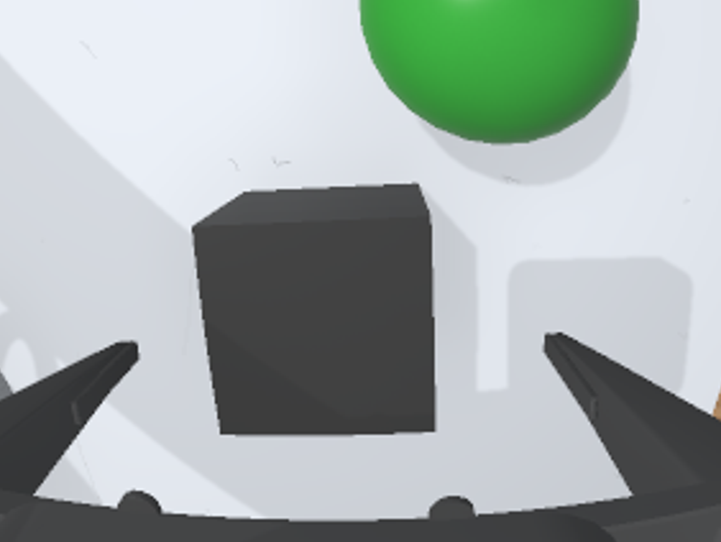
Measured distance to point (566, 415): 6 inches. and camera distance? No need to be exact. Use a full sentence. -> Point (566, 415) is at a depth of 6 inches.
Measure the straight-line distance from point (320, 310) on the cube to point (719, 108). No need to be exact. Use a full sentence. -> Point (320, 310) on the cube and point (719, 108) are 4 inches apart.
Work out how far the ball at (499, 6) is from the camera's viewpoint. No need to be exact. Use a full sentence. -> In camera coordinates, the ball at (499, 6) has a depth of 3 inches.
